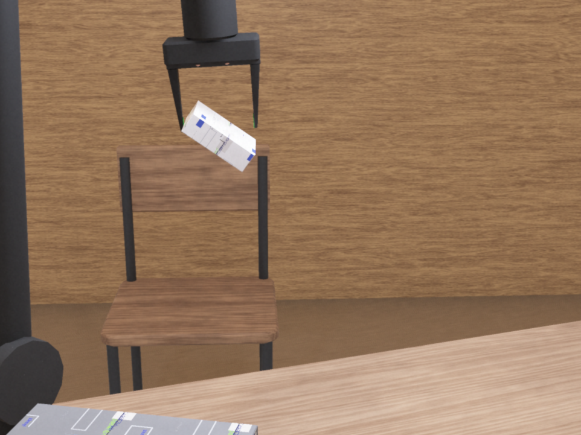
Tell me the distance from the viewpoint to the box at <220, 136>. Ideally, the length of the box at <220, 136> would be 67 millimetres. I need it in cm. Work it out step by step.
Real size ≈ 8.9 cm
Opposite edges: (188, 115), (252, 157)
Size in the image = √((252 - 188)² + (157 - 115)²) = 77 px
Focal length ≈ 830 px
Distance from the camera = focal length × real size / size in the image = 830 × 8.9 / 77 = 95.9 cm
